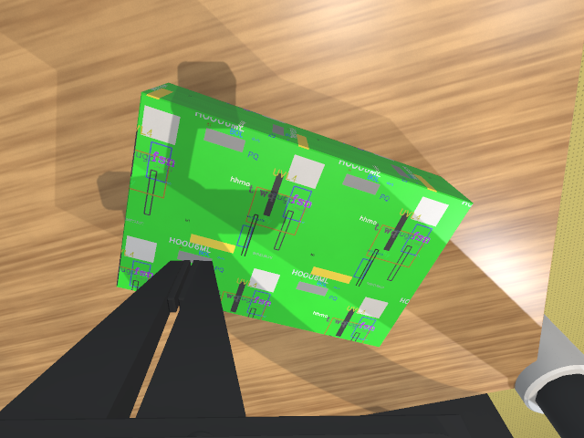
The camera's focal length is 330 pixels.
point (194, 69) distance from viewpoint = 23.6 centimetres
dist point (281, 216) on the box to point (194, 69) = 12.2 centimetres
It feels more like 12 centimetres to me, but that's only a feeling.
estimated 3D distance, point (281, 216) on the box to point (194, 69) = 12.2 centimetres
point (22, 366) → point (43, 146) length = 27.2 centimetres
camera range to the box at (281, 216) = 23.2 centimetres
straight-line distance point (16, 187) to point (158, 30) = 17.7 centimetres
